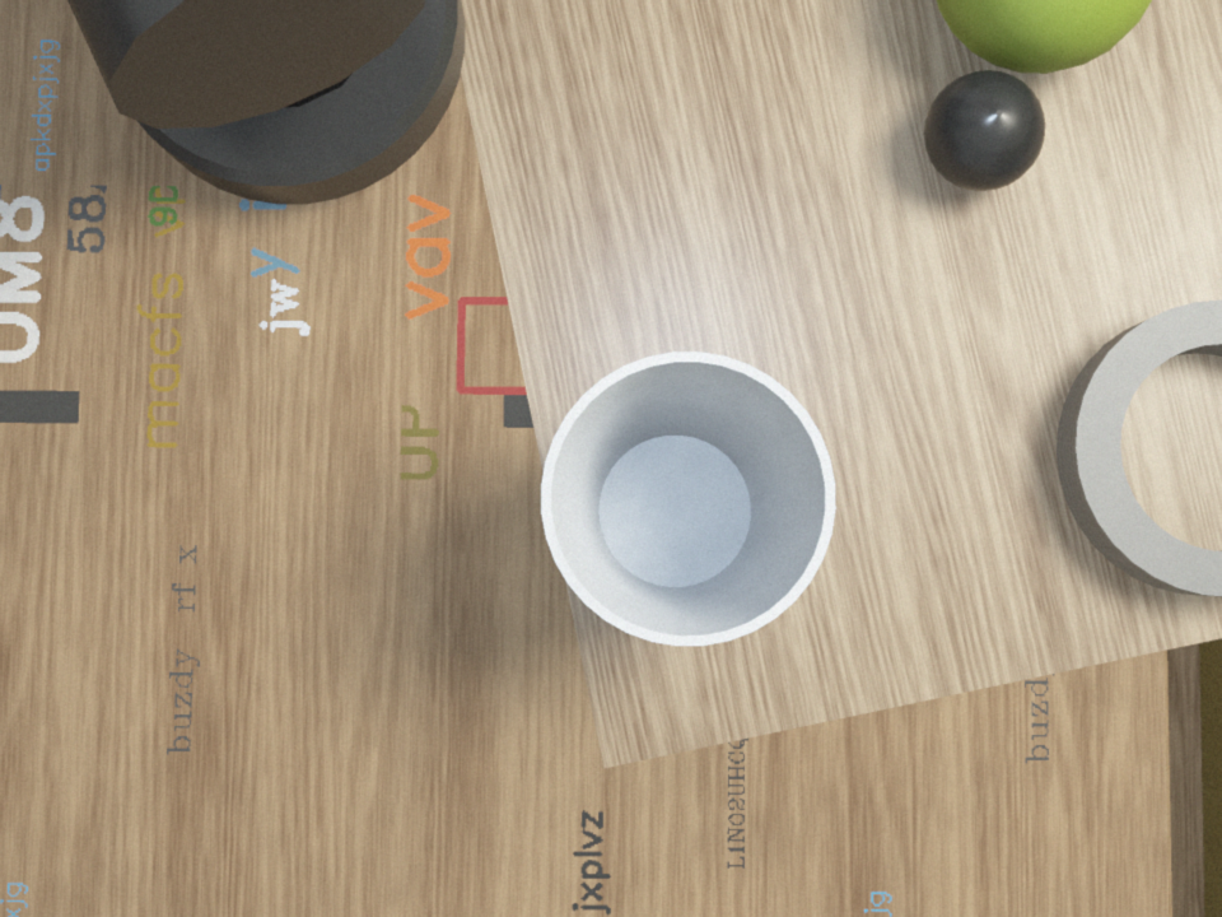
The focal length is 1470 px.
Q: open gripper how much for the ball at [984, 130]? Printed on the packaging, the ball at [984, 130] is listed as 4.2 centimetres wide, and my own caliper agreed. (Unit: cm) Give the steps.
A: True span = 4.2 cm (as stated)
No estimate is needed, so the answer is 4.2 cm.
